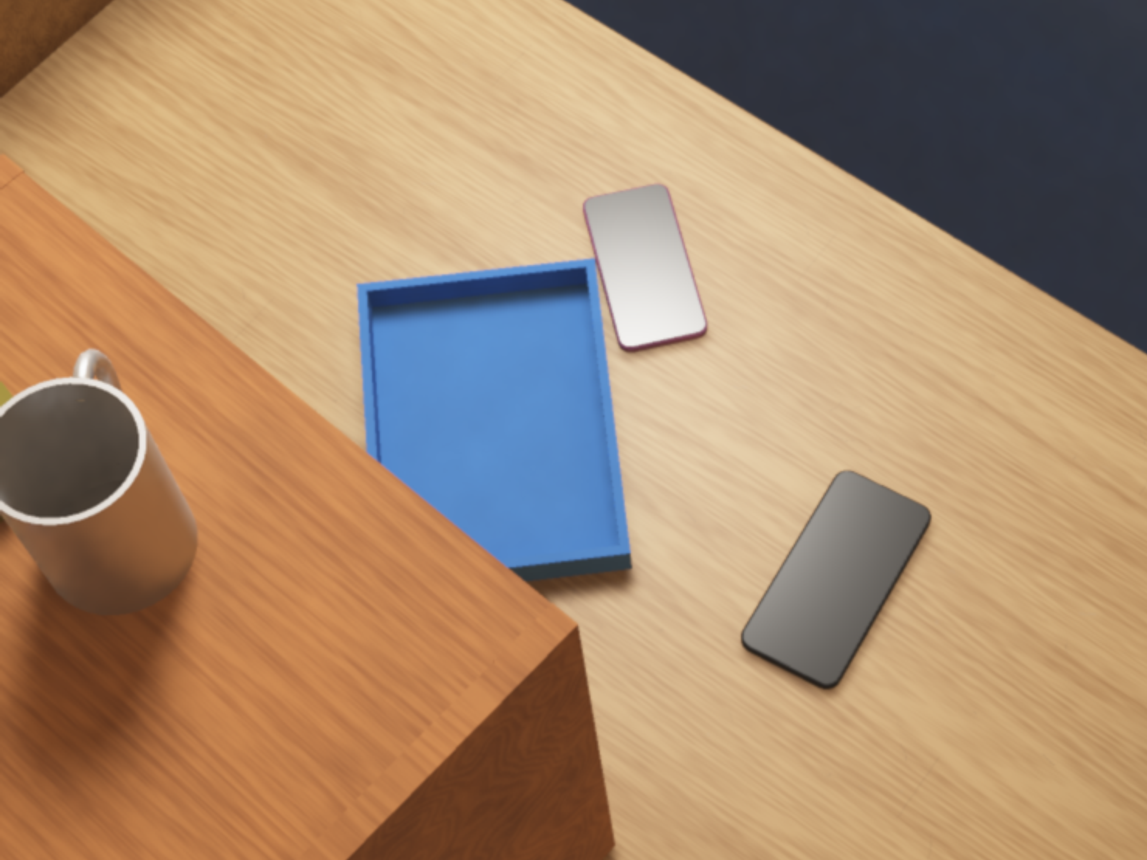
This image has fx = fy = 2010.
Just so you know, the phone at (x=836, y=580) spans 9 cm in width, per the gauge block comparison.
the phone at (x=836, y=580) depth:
166 cm
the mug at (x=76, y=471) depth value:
119 cm
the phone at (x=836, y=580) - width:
9 cm
